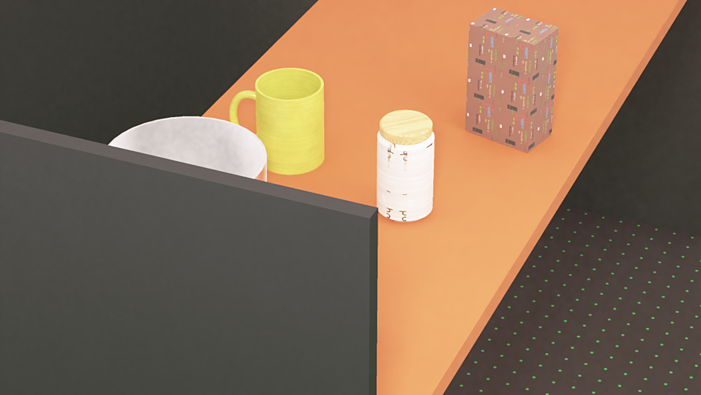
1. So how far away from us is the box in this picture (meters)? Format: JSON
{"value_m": 2.4}
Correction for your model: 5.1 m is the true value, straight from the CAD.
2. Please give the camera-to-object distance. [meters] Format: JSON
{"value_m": 5.1}
